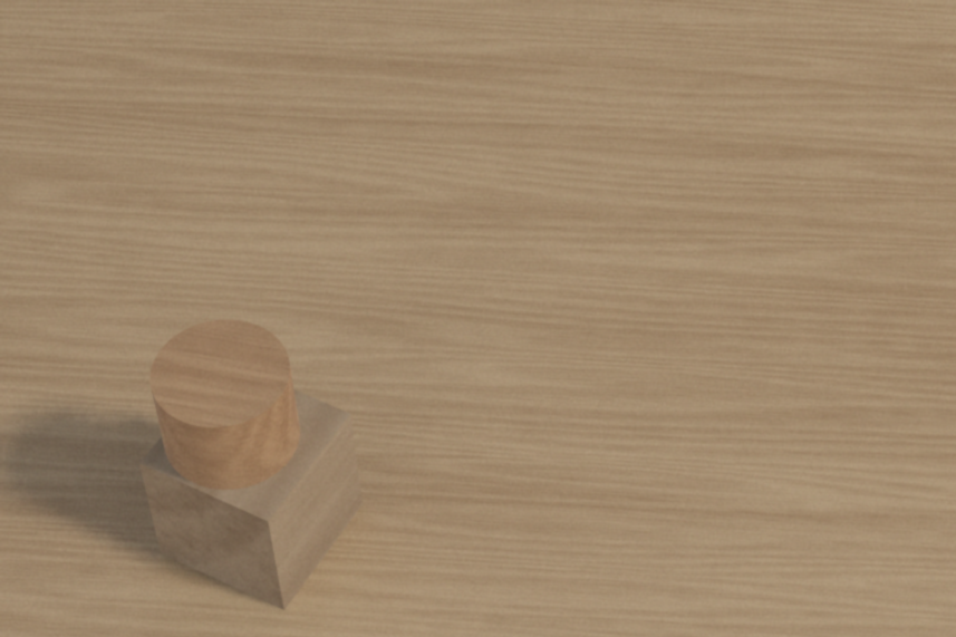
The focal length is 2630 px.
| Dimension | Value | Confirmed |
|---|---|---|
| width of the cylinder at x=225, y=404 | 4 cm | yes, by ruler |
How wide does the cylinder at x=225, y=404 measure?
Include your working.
Physical size ≈ 4.0 cm (your figure)
There's nothing to calculate: the width is 4.0 cm.
